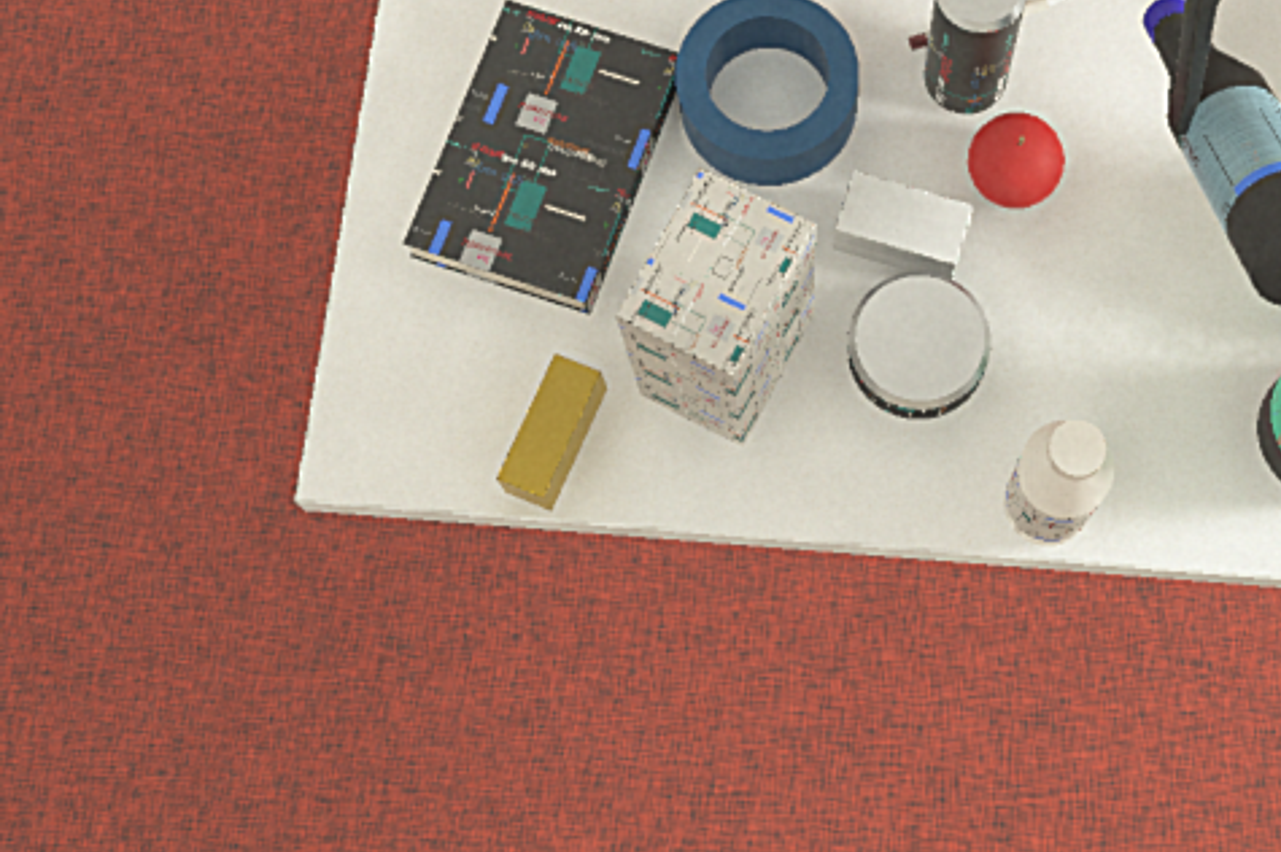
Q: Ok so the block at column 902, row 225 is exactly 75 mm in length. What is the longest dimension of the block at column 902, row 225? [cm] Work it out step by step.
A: Actual size ≈ 7.5 cm (as stated)
Answer: 7.5 cm
